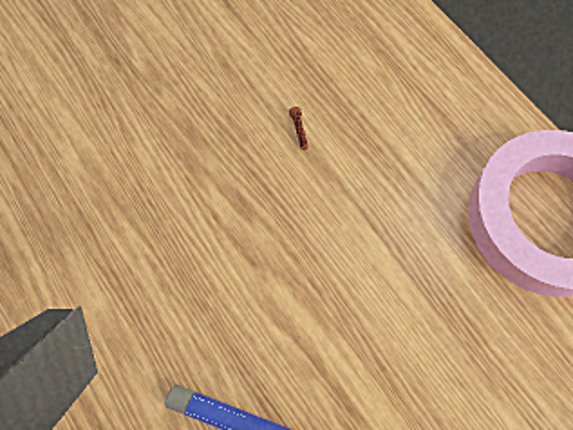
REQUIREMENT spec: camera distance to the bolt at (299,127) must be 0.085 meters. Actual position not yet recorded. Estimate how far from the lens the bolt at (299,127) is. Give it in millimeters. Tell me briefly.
333 mm from the camera.
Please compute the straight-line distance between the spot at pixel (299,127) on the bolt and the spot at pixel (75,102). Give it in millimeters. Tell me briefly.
Around 171 mm, point to point.
